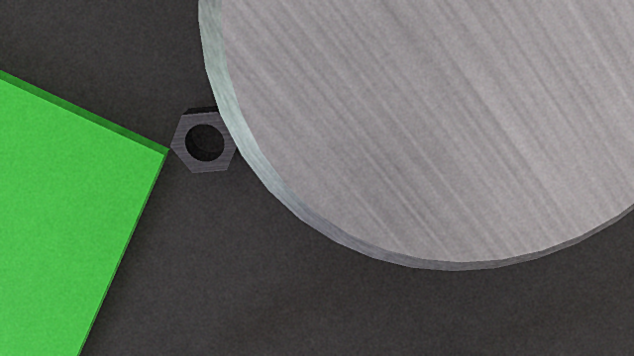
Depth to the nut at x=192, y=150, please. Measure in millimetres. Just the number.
112
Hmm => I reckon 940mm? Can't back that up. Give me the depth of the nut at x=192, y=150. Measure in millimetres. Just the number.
112
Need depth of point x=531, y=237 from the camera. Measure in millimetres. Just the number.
85
